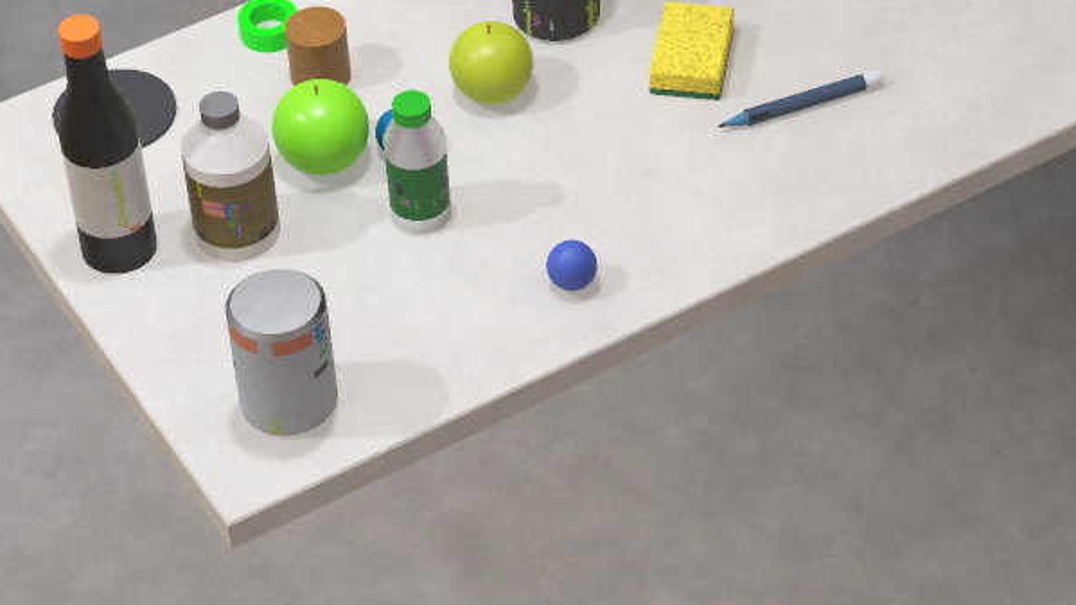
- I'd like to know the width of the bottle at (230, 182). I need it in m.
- That'd be about 0.07 m.
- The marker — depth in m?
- The marker sits about 2.61 m away.
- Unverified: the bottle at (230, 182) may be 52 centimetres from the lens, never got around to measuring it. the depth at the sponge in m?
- 2.63 m.
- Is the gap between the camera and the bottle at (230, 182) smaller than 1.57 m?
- nope
